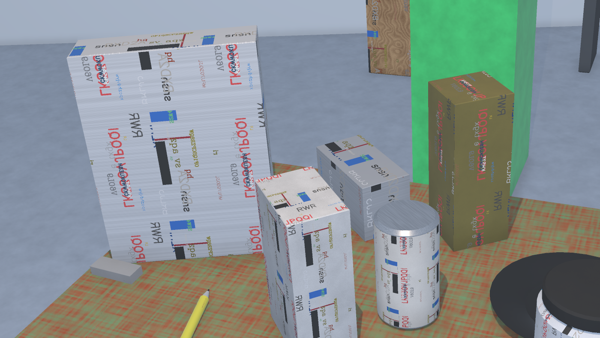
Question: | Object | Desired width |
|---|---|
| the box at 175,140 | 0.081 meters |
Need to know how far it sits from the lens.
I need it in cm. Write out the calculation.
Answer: Real size ≈ 20.5 cm
Edge pixels: (88, 153), (269, 138)
Size in pixels = sqrt((269 - 88)^2 + (153 - 138)^2) = 182 px
Focal length ≈ 830 px
Depth = focal length * real size / size in pixels = 830 * 20.5 / 182 = 93.5 cm
